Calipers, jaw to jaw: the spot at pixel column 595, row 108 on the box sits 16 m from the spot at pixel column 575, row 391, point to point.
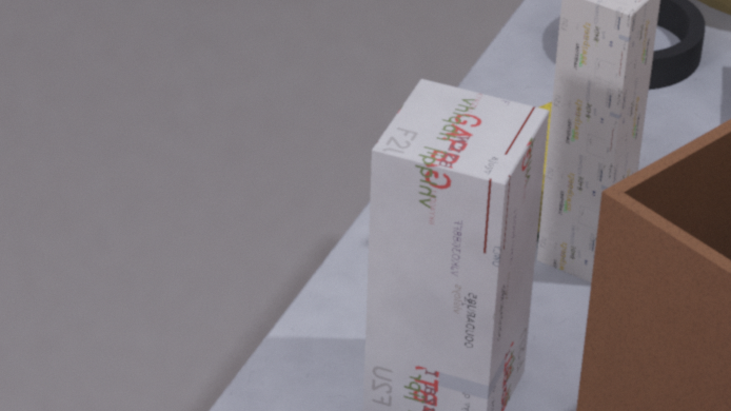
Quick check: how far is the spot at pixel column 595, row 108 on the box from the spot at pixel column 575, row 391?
Roughly 15.7 centimetres. The 16 m figure must have the wrong number or unit.

